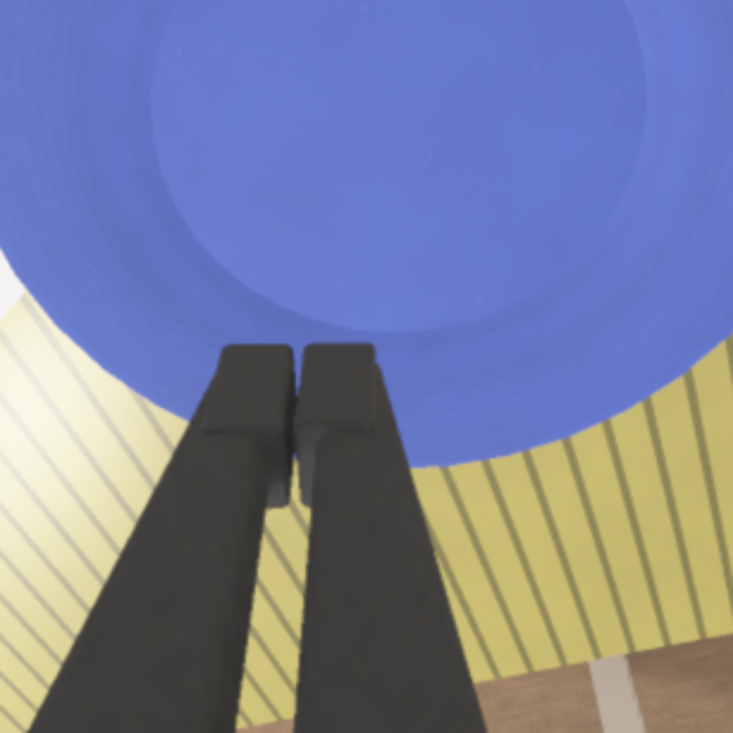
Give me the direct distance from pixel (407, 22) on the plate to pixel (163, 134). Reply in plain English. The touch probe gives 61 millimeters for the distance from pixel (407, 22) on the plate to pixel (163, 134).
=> That's given as 61 millimeters.
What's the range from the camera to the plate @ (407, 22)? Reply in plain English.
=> That's 183 millimeters.
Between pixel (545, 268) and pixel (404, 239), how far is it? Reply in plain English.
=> 36 millimeters
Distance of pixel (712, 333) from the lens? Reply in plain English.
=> It's 224 millimeters away.
